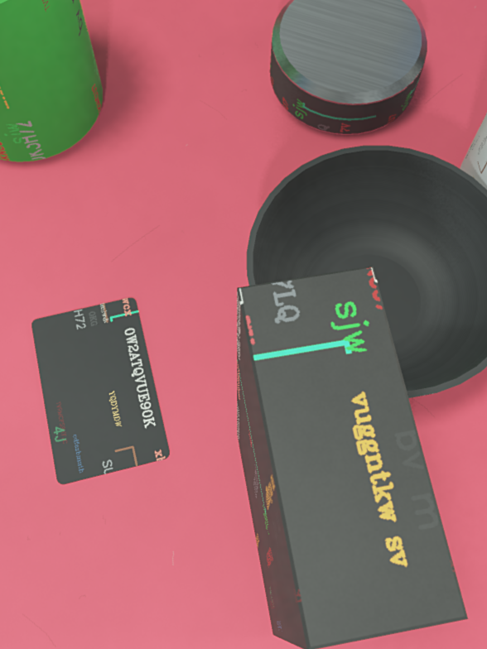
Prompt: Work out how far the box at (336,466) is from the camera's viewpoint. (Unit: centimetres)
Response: 17.8

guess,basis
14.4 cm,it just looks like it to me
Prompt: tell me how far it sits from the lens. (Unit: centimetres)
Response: 17.8

